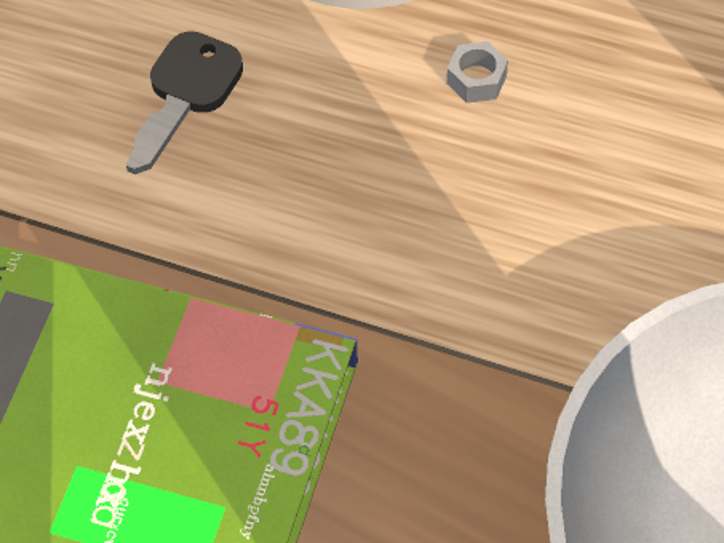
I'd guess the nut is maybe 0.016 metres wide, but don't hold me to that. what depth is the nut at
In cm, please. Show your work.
Real size ~ 1.4 cm
Edge pixels: (450, 60), (503, 83)
Size in pixels = sqrt((503 - 450)**2 + (83 - 60)**2) = 58 px
Focal length ~ 1940 px
Distance from the camera = focal length * real size / size in pixels = 1940 * 1.4 / 58 = 46.8 cm
